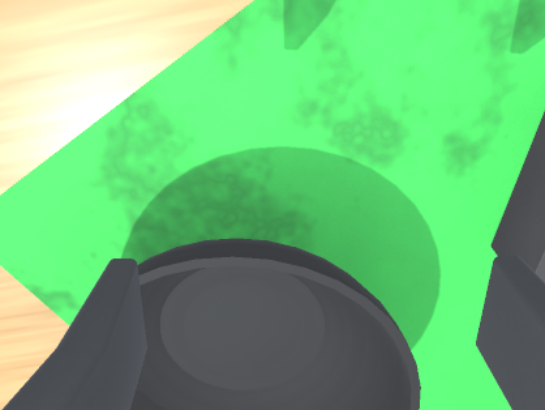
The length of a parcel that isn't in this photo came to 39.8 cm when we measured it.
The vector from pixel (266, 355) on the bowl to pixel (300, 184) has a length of 7.5 cm.
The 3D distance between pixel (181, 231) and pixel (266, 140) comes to 4.6 cm.
